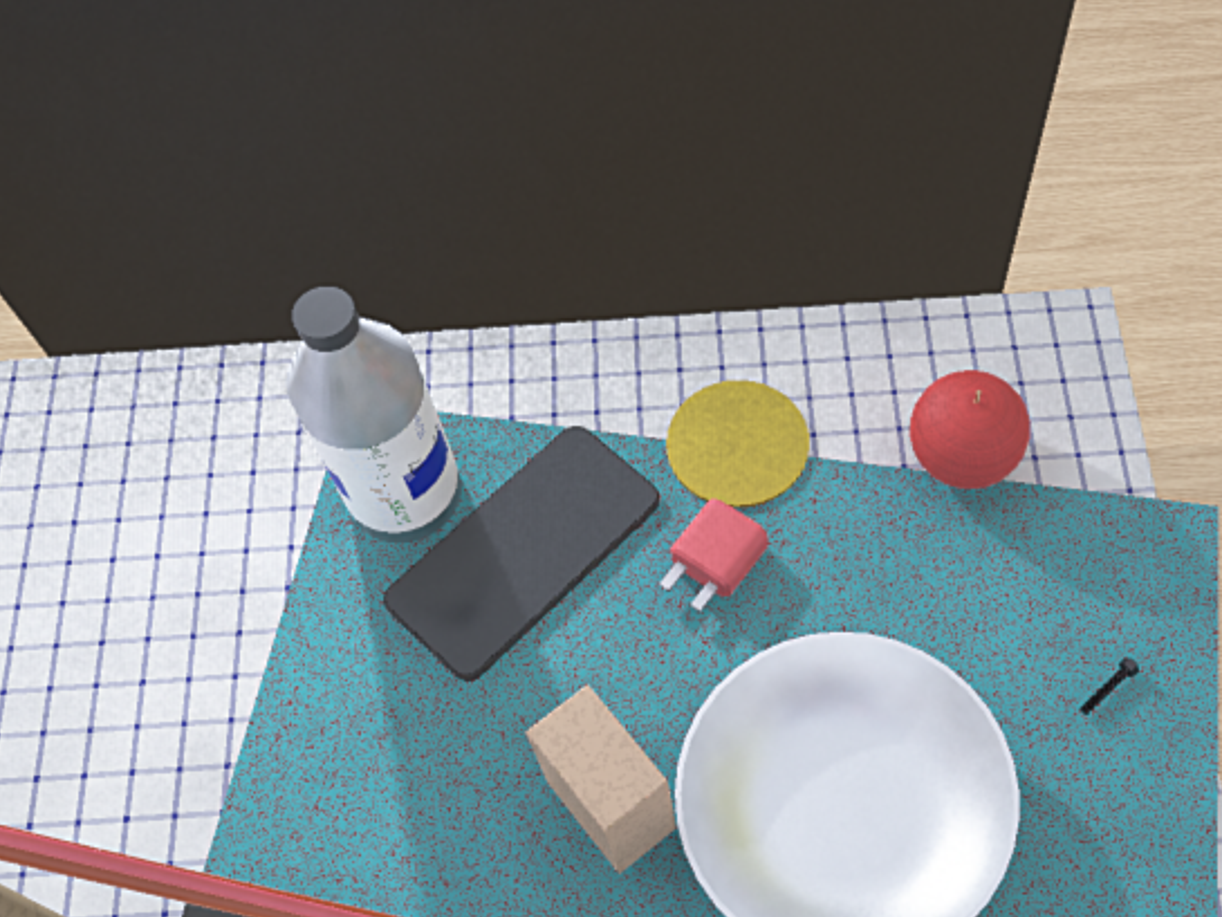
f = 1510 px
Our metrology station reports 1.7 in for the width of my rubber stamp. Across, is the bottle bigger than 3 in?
No

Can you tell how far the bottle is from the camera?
30.4 in

